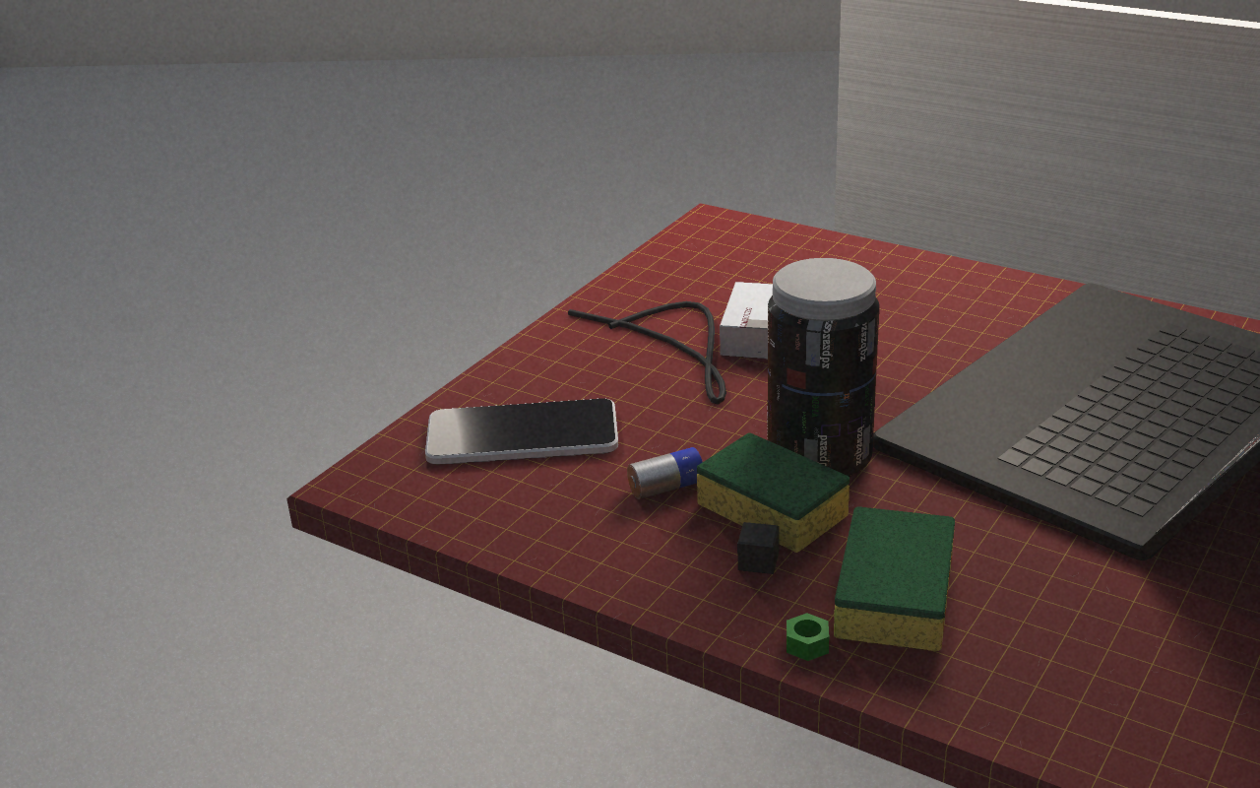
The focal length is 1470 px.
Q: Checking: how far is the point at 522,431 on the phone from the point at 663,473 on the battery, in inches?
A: ~5.3 in
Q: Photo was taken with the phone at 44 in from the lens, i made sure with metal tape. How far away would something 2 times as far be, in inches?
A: 88 in
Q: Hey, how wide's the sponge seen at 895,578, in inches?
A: ~2.6 in
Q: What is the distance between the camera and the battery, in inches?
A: ~40.9 in
